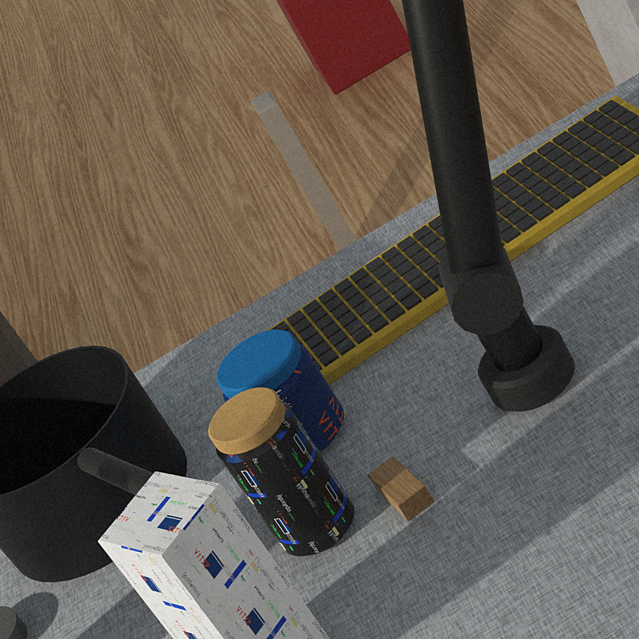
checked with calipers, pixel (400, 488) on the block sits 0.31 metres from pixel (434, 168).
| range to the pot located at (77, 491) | 1.79 metres |
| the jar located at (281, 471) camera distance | 1.63 metres |
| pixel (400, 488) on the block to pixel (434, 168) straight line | 0.31 metres |
